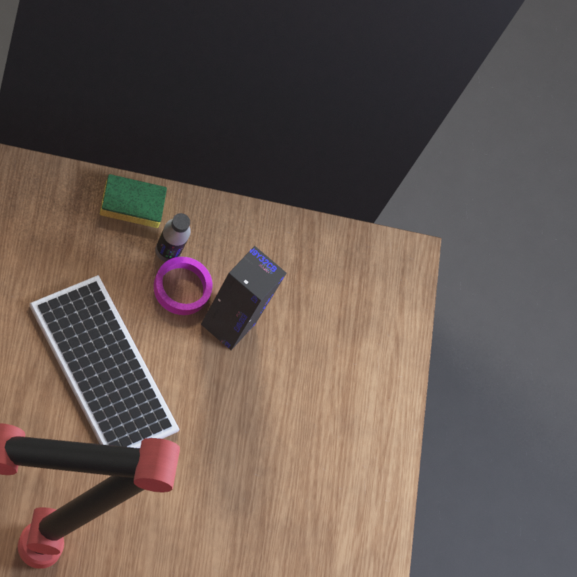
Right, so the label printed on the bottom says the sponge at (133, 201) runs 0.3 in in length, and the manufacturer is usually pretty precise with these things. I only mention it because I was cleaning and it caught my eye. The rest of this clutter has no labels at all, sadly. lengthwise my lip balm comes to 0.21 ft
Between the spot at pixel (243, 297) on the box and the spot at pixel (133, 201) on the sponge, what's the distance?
around 1.1 ft
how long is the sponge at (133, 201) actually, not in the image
That 0.3 in doesn't fit this picture. I'd estimate 0.3 ft.
